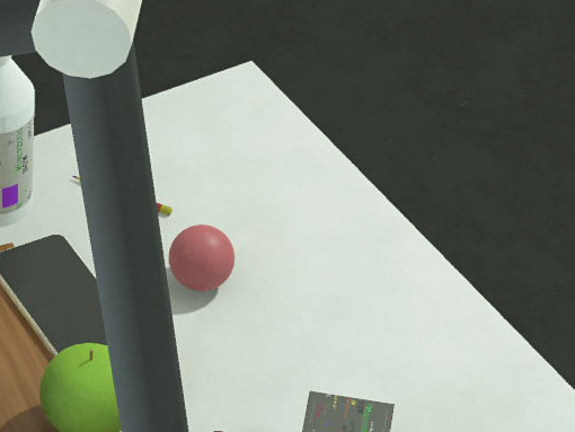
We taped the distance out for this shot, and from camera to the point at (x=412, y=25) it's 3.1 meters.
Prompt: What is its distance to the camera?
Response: 3.1 meters

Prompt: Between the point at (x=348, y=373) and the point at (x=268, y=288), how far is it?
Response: 0.09 meters

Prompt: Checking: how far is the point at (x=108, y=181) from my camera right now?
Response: 1.14 meters

